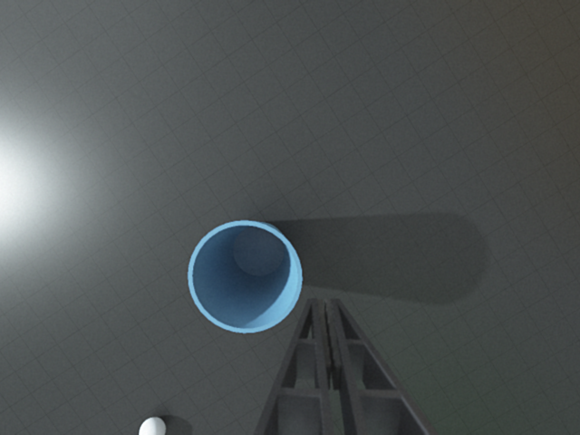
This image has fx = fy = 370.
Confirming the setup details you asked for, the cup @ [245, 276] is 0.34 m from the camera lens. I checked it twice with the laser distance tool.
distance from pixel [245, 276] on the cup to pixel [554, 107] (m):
0.322
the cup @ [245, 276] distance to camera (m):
0.34
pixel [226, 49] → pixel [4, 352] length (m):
0.372
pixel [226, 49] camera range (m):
0.335
